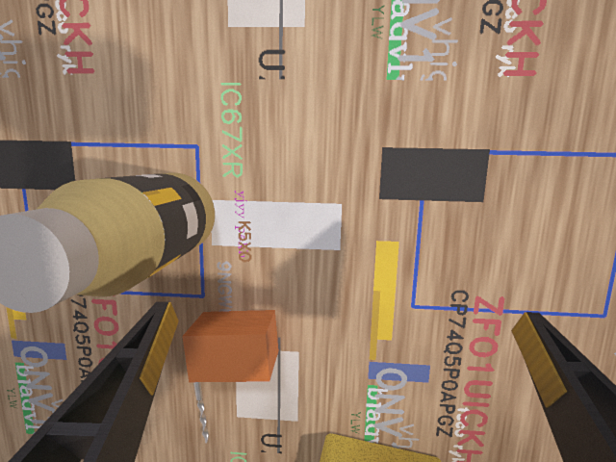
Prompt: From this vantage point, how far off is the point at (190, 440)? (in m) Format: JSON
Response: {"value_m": 0.236}

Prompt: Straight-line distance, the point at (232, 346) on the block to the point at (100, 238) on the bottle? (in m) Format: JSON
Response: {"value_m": 0.095}

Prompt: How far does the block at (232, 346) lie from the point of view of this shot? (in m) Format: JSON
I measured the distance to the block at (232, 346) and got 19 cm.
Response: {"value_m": 0.19}

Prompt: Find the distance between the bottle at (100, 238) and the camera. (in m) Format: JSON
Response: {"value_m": 0.119}

